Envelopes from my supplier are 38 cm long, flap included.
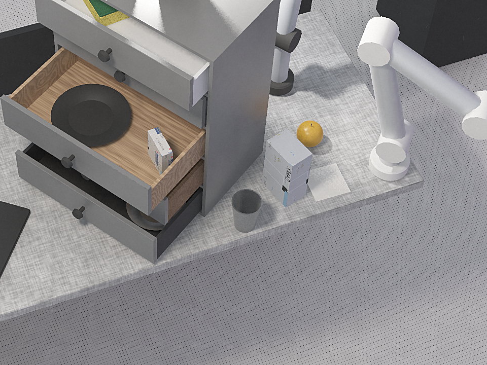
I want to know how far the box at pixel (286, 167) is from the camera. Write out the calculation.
True size ~ 11.5 cm
Endpoints: (263, 165), (309, 170)
Apparent size = sqrt((309 - 263)**2 + (170 - 165)**2) = 46 px
Focal length ~ 1220 px
Distance = focal length * true size / apparent size = 1220 * 11.5 / 46 = 305.0 cm
